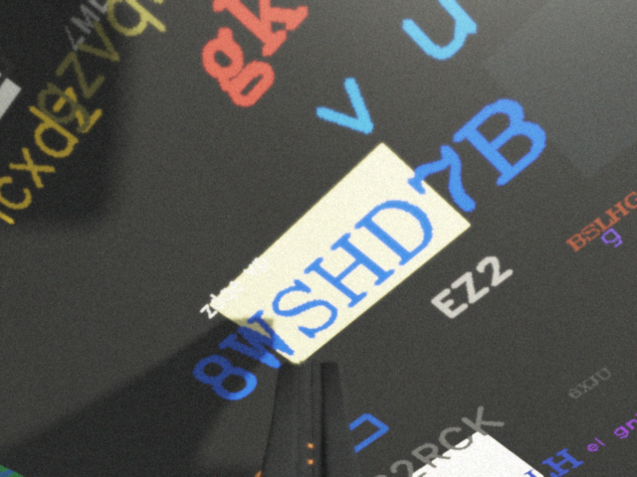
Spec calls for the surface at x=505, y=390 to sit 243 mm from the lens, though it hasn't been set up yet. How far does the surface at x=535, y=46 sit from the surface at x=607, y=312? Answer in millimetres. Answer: Approximately 81 mm
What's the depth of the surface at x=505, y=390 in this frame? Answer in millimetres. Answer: Approximately 189 mm
